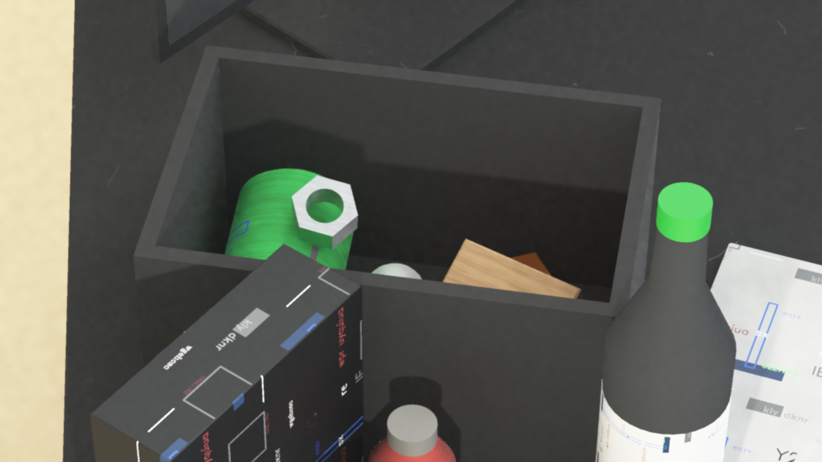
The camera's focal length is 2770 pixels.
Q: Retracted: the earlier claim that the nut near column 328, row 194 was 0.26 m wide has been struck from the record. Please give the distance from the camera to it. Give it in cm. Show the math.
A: True size ≈ 4.0 cm
Endpoints: (294, 220), (354, 205)
Size in pixels = √((354 - 294)² + (220 - 205)²) = 62 px
Depth = focal length × true size / size in pixels = 2770 × 4.0 / 62 = 178.7 cm
